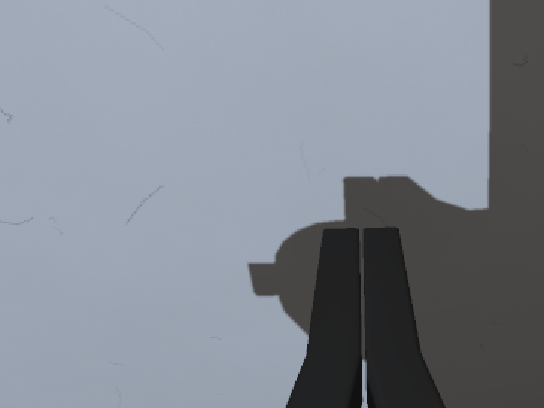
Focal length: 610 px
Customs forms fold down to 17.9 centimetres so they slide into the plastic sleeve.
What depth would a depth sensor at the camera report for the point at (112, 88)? The point at (112, 88) has a depth from the camera of 13.7 centimetres.
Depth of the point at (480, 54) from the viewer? The distance between the lens and the point at (480, 54) is 12 centimetres.
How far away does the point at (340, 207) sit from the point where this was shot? The camera sees the point at (340, 207) at a depth of 15.4 centimetres.
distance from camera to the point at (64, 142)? The point at (64, 142) sits 14.9 centimetres from the camera.
